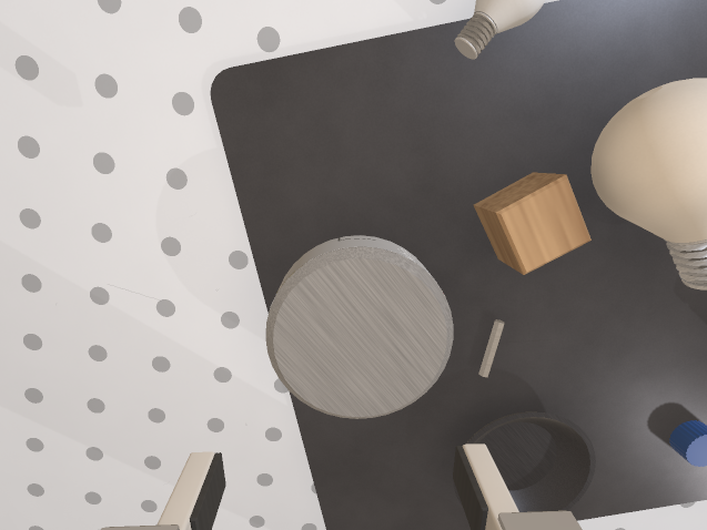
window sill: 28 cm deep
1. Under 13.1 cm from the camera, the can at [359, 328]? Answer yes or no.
No
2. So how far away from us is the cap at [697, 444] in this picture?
Close to 21.8 cm.
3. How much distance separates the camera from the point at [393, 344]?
I'd estimate 17.1 cm.
